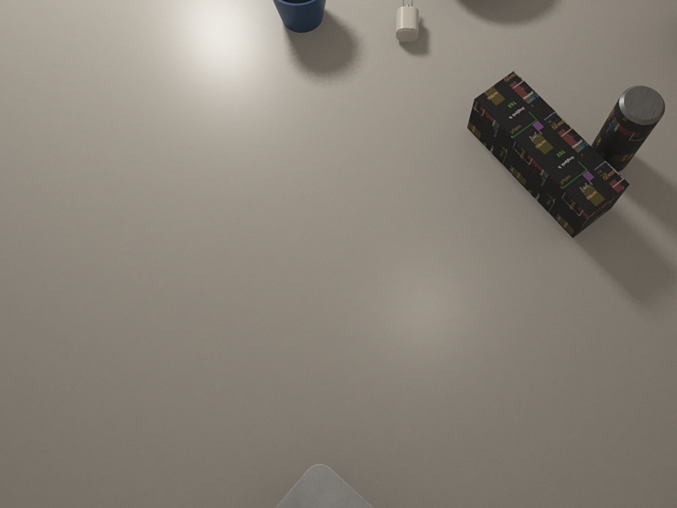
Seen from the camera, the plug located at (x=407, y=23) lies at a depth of 41 inches.
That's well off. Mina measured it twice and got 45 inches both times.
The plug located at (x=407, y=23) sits 45 inches from the camera.
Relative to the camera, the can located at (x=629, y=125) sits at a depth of 38 inches.
